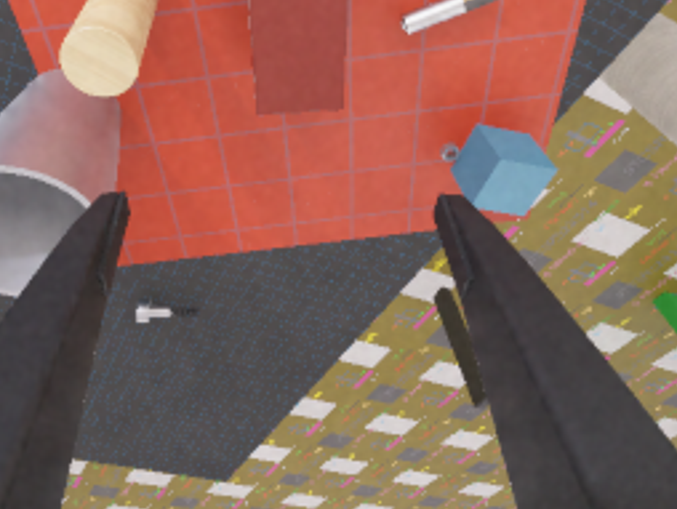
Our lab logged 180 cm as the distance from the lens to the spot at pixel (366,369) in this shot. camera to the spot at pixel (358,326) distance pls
It's 37.3 cm away.

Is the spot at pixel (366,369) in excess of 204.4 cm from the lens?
no

